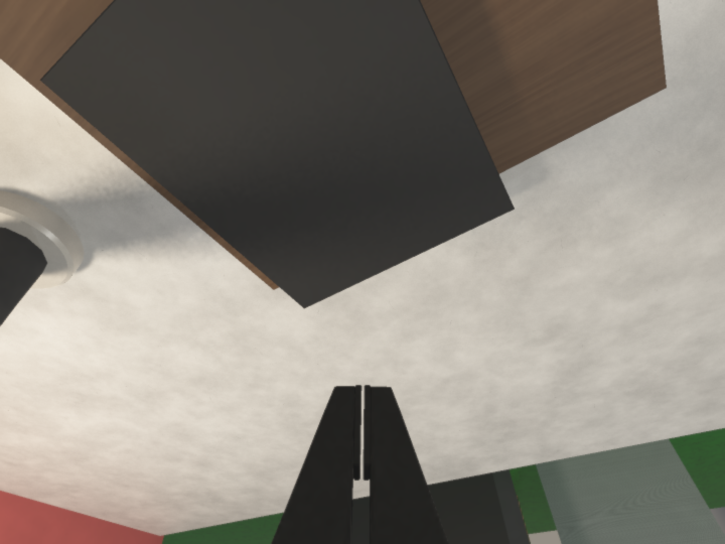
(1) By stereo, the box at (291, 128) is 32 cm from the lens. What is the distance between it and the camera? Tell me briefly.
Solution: Based on your figure, 32 cm.
